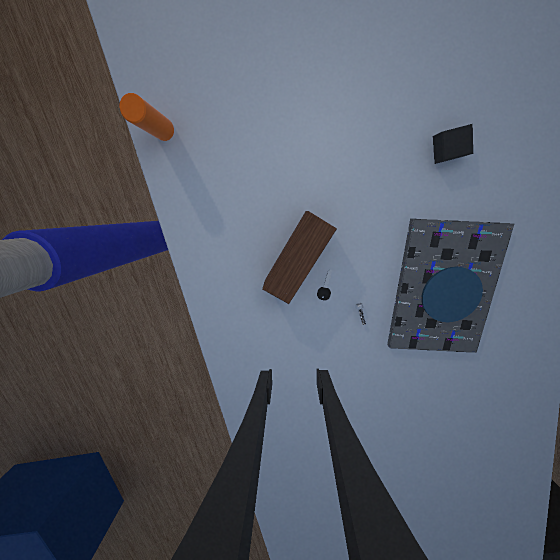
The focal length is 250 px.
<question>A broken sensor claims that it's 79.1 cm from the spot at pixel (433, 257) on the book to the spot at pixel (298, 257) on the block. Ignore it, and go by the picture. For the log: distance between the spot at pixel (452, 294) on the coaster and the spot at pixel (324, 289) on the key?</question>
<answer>18.6 cm or so.</answer>
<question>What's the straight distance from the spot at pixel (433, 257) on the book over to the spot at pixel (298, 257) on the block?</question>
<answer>It's about 19.9 cm.</answer>
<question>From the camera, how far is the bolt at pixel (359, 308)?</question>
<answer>Maybe 37.4 cm.</answer>
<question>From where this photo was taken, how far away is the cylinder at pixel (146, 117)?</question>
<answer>Roughly 26.2 cm from the viewpoint.</answer>
